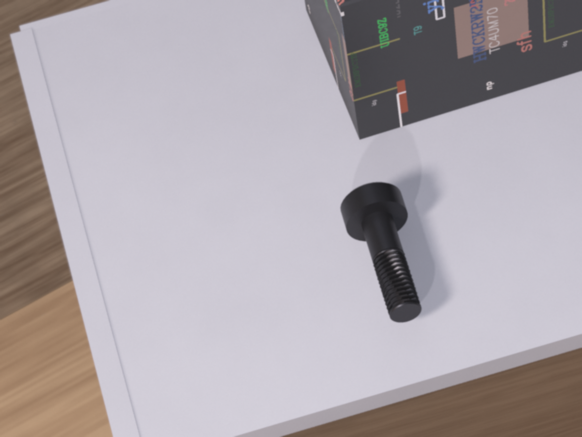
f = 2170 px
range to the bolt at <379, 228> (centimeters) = 76.6
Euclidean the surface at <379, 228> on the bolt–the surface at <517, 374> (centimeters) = 9.9
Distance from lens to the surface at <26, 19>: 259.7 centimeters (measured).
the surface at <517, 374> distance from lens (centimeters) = 85
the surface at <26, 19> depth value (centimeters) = 259.7
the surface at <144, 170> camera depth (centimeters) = 83.8
